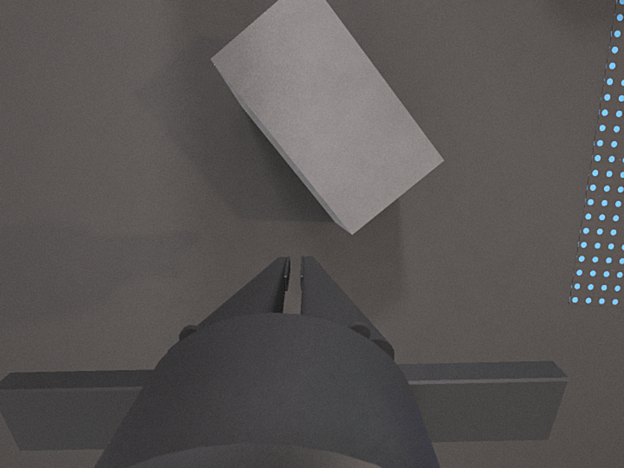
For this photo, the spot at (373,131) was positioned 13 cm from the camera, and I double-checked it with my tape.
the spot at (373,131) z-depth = 13 cm
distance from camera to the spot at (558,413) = 22.1 cm
